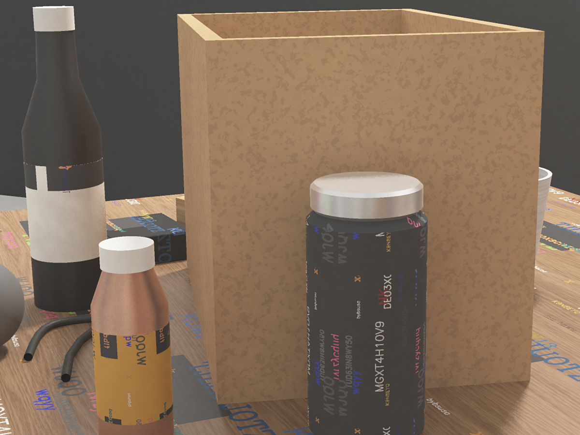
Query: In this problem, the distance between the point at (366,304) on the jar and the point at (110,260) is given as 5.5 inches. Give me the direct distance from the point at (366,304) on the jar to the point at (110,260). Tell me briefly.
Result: Straight line: 5.5 inches.
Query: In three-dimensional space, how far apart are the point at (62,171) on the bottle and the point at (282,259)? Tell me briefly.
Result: It comes to 9.5 inches.
